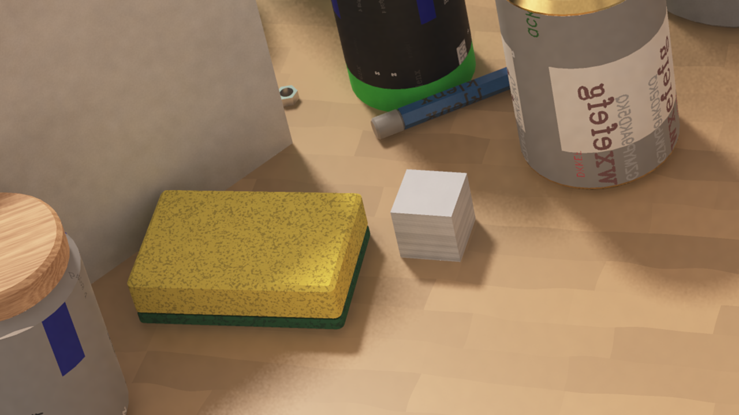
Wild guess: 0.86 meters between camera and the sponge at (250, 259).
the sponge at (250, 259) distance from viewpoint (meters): 1.05
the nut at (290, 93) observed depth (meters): 1.17
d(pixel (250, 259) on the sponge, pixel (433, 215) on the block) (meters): 0.08
